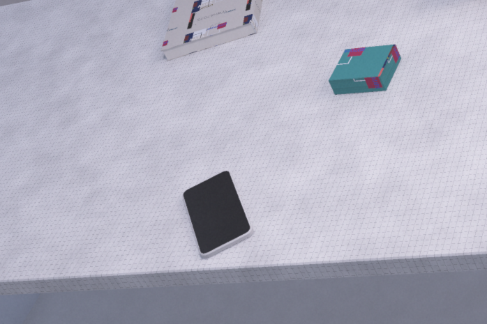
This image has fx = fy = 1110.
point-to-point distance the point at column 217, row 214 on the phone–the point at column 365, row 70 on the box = 0.3 m.
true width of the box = 0.09 m.
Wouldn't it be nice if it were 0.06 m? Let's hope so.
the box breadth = 0.09 m.
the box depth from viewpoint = 1.58 m.
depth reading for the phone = 1.48 m.
